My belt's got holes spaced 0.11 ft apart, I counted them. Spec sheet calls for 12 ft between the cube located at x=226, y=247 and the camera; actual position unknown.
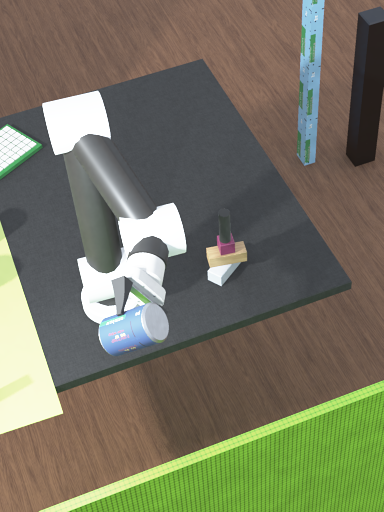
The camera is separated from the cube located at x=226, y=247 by 7.2 ft.
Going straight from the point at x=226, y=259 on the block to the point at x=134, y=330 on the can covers 1.6 ft.
